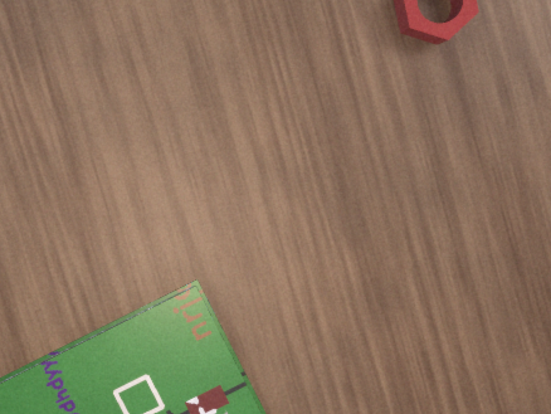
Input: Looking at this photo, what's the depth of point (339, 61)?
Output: Approximately 260 mm
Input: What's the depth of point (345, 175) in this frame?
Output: Approximately 265 mm
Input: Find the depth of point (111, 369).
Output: Approximately 254 mm
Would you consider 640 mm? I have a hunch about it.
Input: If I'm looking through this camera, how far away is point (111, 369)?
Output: Approximately 254 mm
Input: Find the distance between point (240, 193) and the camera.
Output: Approximately 263 mm
